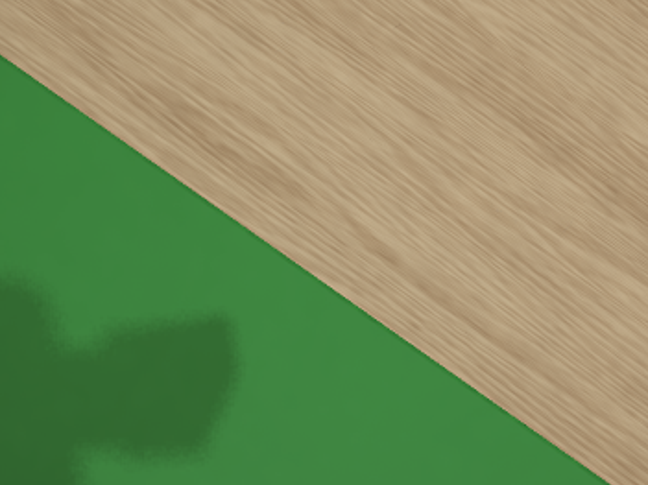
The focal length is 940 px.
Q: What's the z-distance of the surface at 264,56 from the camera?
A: 1.118 meters
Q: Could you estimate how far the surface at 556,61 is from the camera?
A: 1.216 meters
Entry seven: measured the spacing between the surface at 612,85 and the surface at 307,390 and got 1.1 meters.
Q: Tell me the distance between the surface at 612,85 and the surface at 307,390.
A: 1.1 meters
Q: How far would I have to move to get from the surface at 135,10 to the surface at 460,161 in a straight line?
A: 0.442 meters
